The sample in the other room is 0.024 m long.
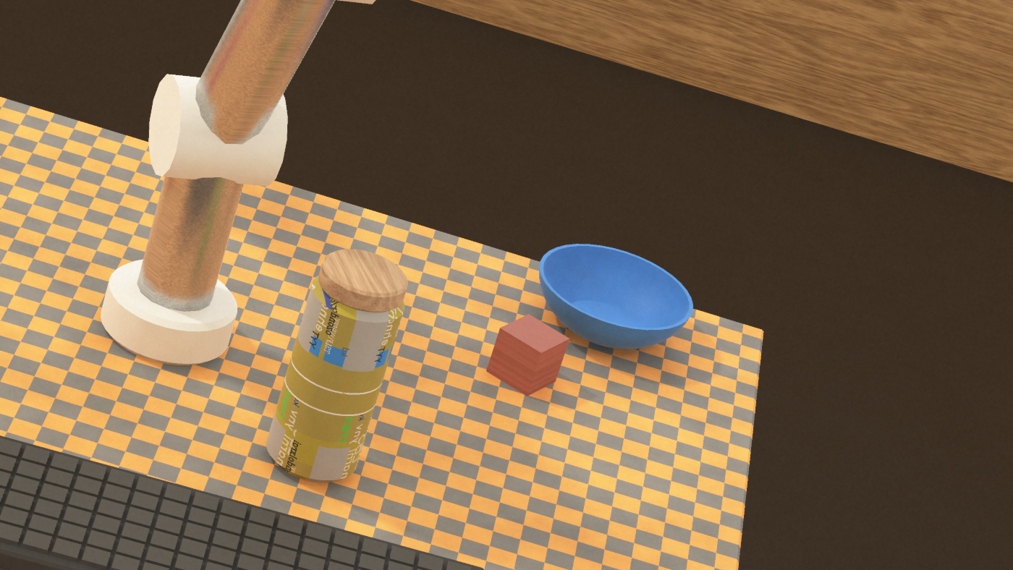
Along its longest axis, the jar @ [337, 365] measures 0.16 m.
